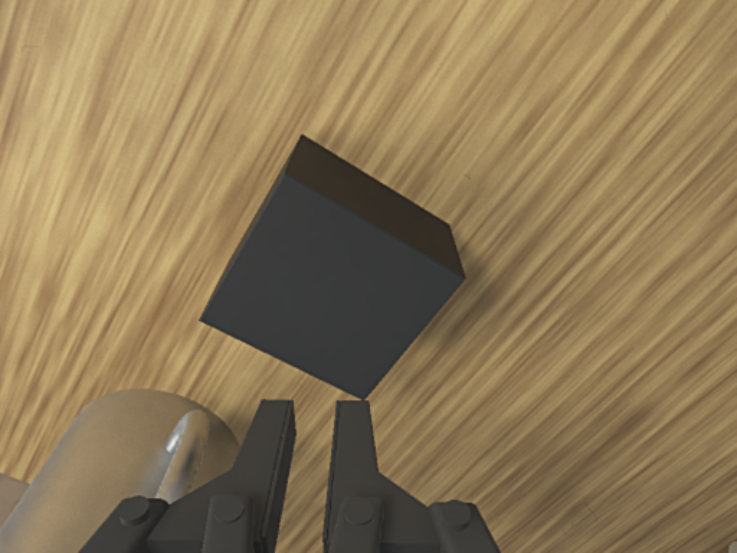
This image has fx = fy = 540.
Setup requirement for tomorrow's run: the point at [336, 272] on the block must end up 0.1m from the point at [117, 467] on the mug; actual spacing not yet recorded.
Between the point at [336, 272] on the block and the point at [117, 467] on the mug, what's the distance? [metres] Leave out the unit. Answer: 0.127
